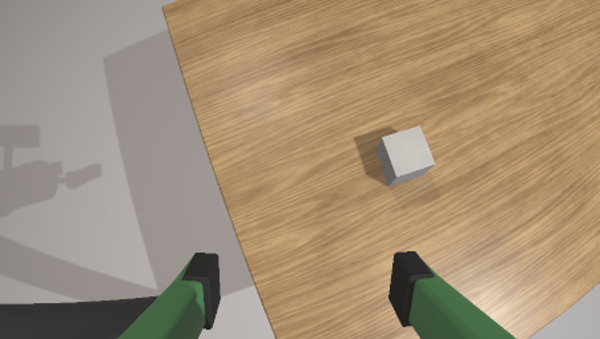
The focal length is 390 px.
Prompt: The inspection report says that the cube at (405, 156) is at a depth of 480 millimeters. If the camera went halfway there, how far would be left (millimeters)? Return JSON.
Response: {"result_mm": 240}

